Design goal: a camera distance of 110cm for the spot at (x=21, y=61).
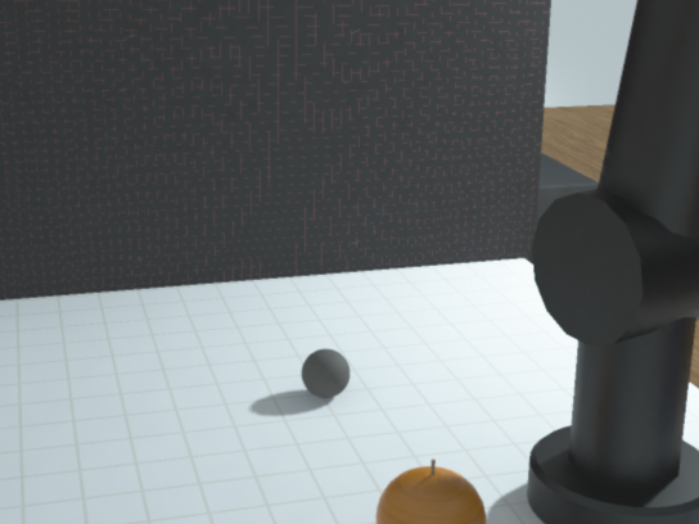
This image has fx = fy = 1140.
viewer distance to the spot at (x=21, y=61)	106.5cm
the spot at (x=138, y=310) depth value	111.4cm
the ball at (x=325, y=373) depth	91.4cm
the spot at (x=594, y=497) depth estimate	72.7cm
